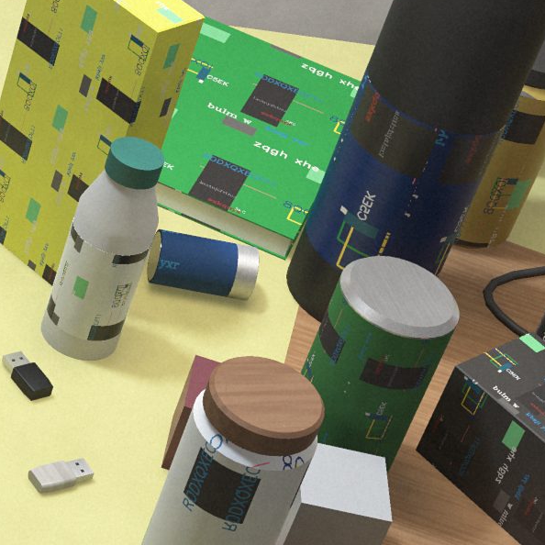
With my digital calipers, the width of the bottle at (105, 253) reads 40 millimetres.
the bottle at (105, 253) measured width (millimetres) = 40
